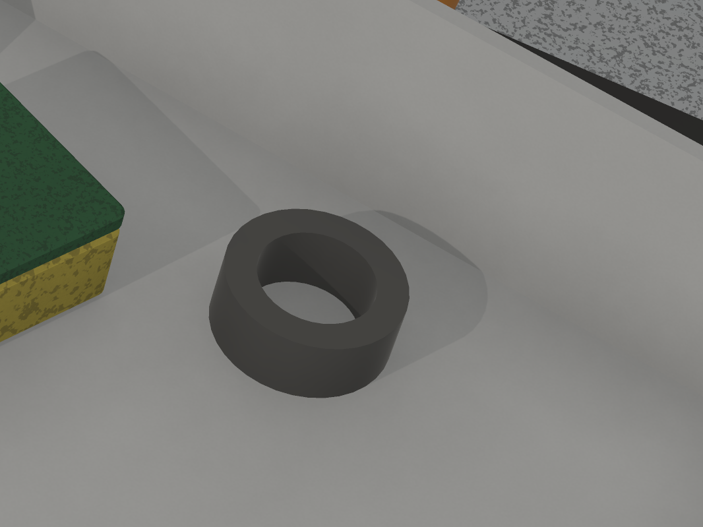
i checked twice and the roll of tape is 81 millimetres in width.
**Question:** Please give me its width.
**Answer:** 81 millimetres

